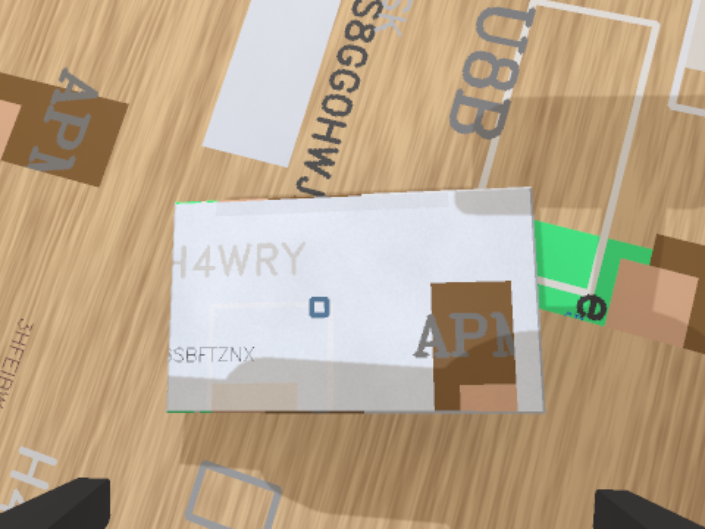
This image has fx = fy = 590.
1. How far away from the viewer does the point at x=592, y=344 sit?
20 centimetres.
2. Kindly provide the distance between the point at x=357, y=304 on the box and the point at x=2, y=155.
16.8 centimetres.
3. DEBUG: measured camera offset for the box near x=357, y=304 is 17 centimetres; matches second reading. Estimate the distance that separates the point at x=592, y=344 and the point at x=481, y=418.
4.4 centimetres.
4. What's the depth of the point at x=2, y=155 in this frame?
23.6 centimetres.
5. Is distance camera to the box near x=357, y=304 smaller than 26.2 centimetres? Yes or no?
Yes.
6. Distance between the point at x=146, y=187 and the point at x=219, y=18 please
7.3 centimetres.
